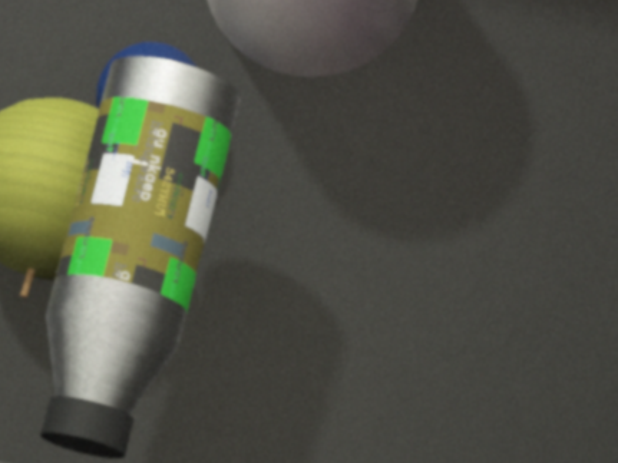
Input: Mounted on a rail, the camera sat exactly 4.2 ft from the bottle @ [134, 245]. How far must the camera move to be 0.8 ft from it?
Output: 3.4 ft.
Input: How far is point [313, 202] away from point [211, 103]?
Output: 0.3 ft.
